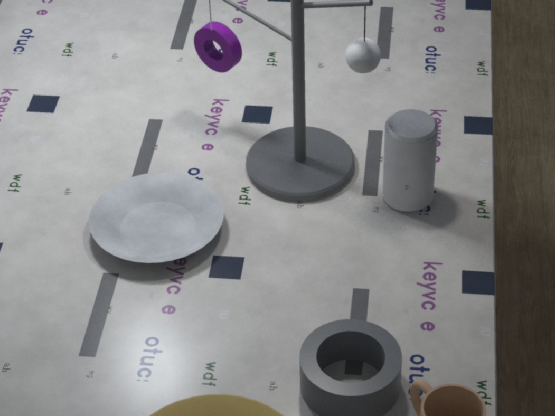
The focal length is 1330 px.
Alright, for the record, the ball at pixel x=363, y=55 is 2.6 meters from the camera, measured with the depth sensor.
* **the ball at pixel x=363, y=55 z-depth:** 2.6 meters
